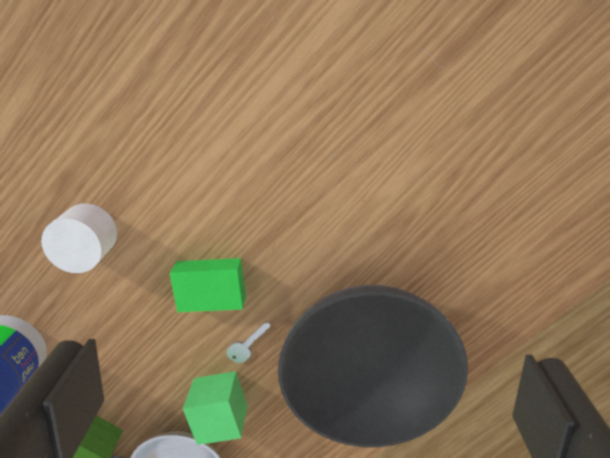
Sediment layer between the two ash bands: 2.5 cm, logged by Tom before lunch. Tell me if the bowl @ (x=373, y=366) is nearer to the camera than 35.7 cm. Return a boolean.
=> False
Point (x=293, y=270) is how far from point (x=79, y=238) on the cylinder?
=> 17.4 cm.
